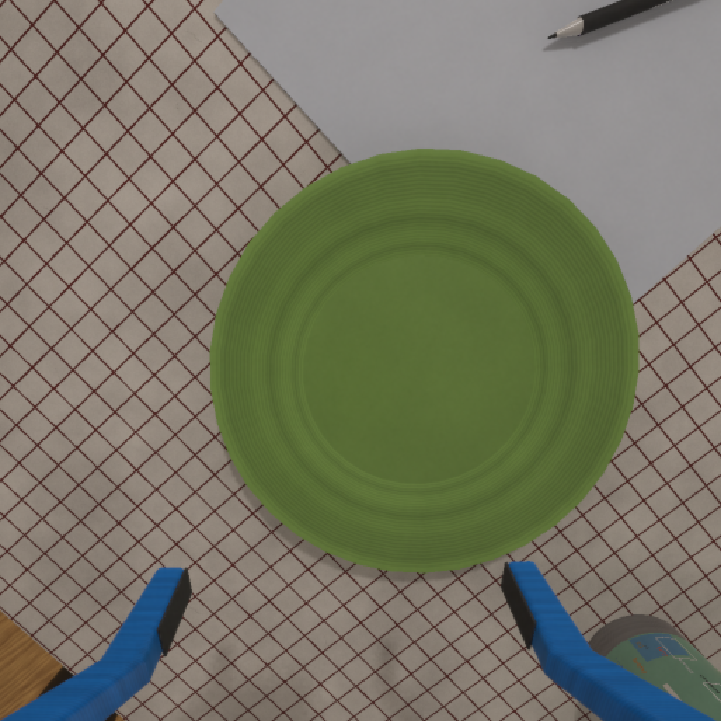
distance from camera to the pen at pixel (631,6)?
Roughly 20.9 cm.
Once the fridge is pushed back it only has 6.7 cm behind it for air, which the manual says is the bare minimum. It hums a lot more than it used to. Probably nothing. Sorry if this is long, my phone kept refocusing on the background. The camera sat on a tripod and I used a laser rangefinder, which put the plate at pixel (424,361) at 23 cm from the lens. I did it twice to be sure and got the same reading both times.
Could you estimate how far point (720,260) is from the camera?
Roughly 23.3 cm.
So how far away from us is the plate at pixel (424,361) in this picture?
23 cm.
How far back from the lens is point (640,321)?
Roughly 23.6 cm.
